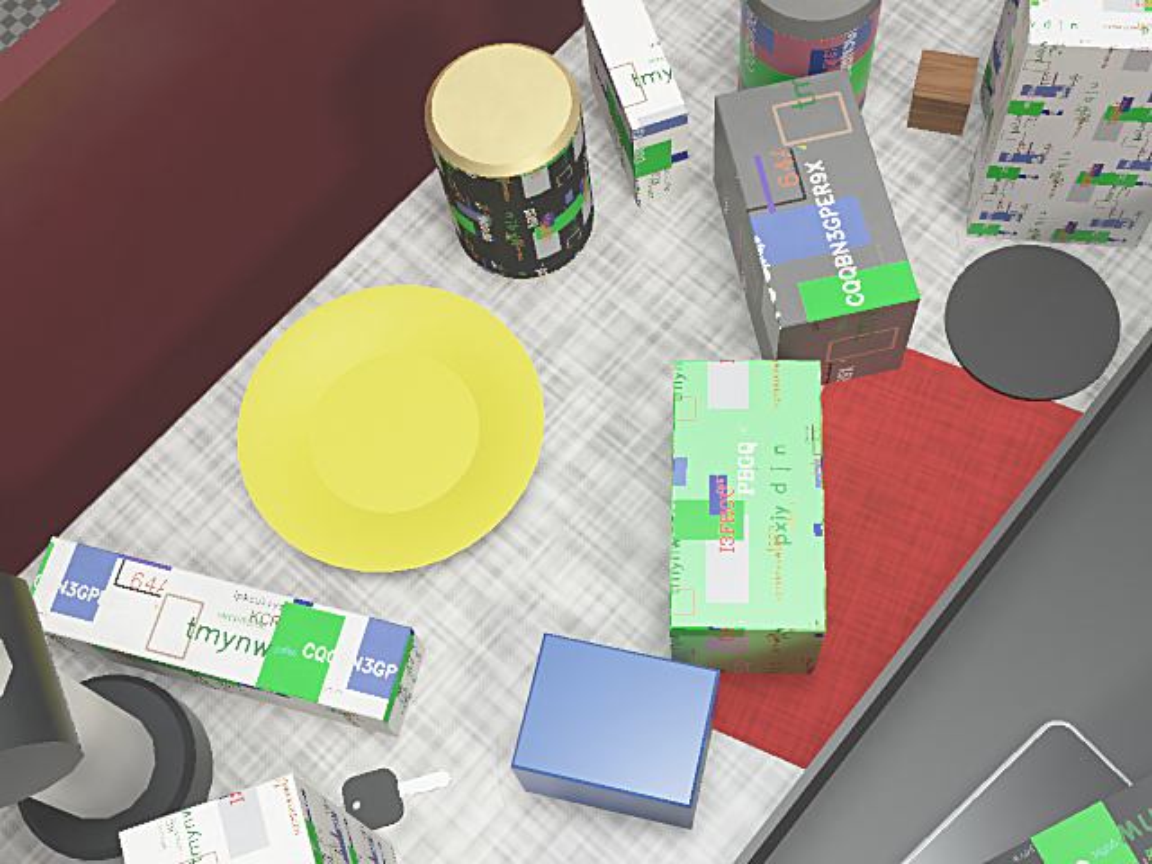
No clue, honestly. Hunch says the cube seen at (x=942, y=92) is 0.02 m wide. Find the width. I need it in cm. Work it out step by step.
Distance ≈ 80.6 cm
Edge pixels: (915, 87), (970, 97)
Apparent size = √((970 − 915)² + (97 − 87)²) = 56 px
Focal length ≈ 1550 px
Actual size = distance × apparent size ÷ focal length = 80.6 × 56 ÷ 1550 = 2.9 cm
